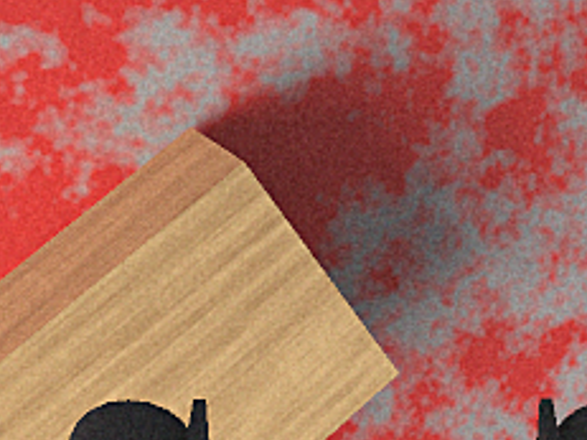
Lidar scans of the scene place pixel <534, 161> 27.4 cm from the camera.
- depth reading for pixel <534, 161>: 27.4 cm
